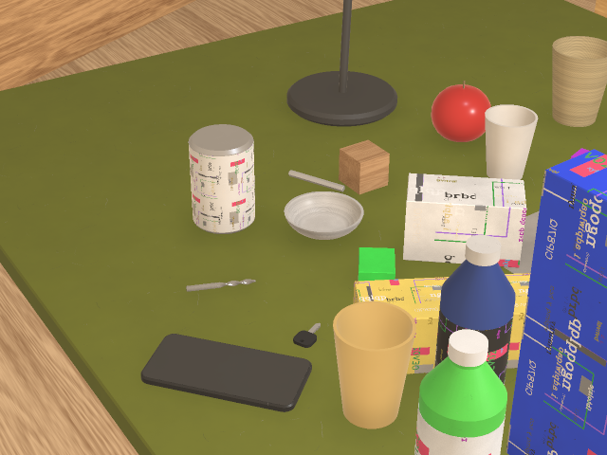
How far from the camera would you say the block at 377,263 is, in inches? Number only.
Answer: 46.4
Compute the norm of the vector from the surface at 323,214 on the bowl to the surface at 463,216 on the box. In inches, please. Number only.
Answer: 7.4
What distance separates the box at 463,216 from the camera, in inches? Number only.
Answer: 46.6
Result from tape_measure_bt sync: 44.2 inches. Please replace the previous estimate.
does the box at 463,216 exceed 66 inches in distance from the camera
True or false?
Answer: false
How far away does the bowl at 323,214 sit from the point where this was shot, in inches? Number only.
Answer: 48.5
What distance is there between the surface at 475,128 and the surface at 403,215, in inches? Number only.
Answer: 7.5
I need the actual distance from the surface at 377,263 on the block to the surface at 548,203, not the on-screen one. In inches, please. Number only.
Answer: 14.2
